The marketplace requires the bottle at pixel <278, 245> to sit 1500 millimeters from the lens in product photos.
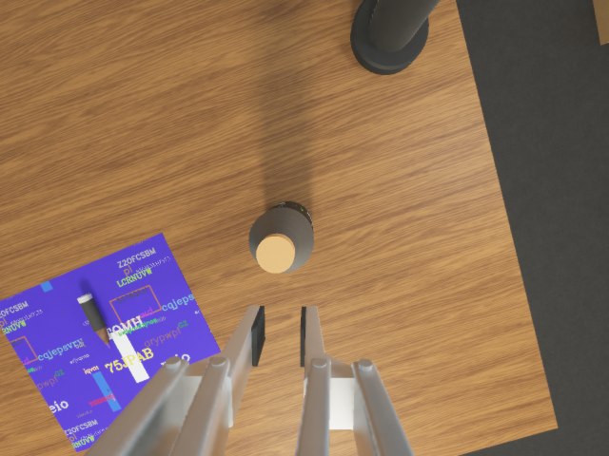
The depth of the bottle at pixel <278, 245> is 230 millimeters.
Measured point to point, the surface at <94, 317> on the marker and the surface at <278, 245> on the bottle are 346 millimeters apart.
